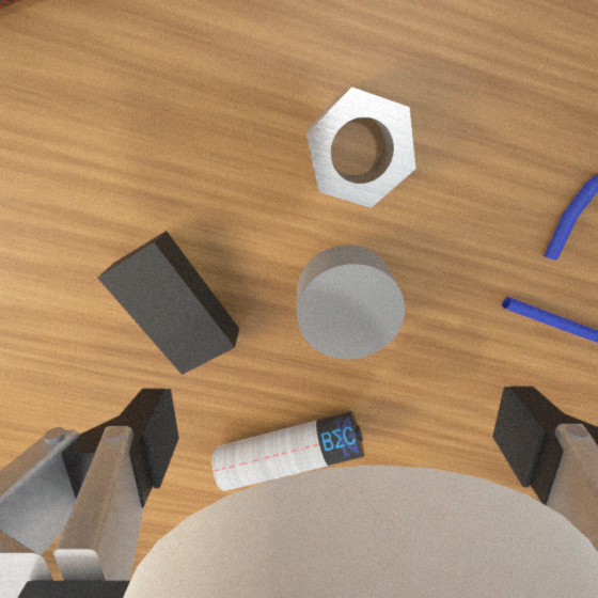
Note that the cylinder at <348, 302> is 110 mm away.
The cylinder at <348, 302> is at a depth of 110 mm.
